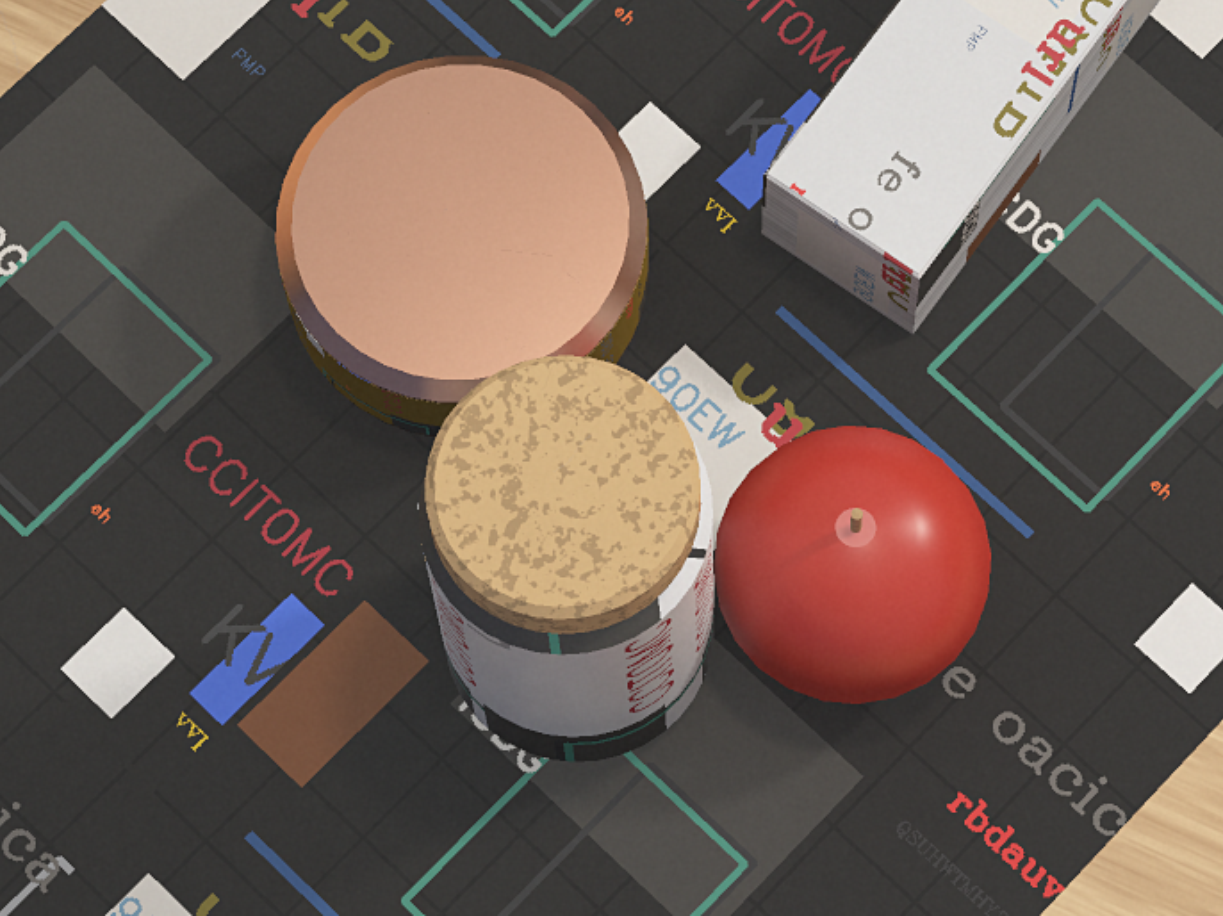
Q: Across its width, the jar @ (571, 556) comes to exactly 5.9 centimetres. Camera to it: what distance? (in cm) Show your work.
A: True size ≈ 5.9 cm (given)
Edge pixels: (427, 560), (712, 556)
Apparent size = √((712 − 427)² + (560 − 556)²) = 285 px
Focal length ≈ 4440 px
Distance = focal length × true size ÷ apparent size = 4440 × 5.9 ÷ 285 = 91.9 cm
